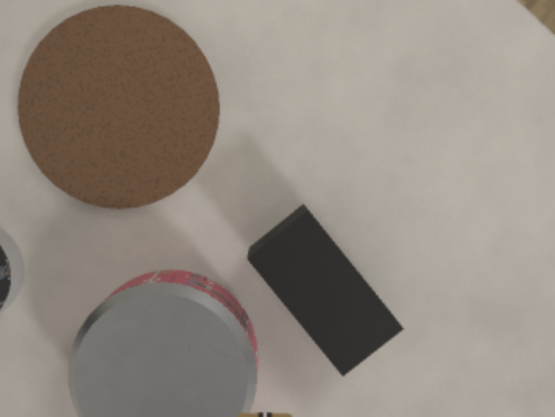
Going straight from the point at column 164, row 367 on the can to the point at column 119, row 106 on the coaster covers 0.12 m.
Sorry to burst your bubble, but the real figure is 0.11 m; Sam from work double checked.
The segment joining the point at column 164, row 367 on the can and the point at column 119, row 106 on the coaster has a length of 0.11 m.
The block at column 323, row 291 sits 0.23 m from the camera.
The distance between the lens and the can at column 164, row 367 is 0.23 m.
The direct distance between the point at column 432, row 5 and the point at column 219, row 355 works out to 0.17 m.
